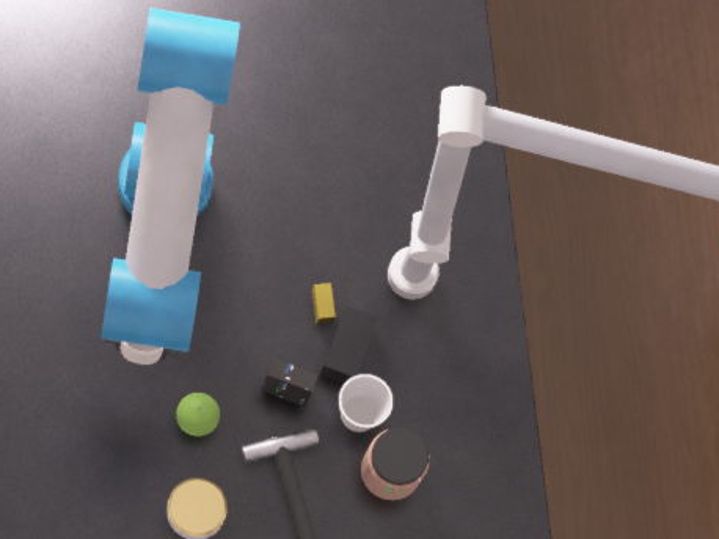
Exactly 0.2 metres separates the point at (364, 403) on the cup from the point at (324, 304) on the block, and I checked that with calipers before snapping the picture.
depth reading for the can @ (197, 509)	4.88 metres
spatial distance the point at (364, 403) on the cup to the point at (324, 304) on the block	0.2 metres
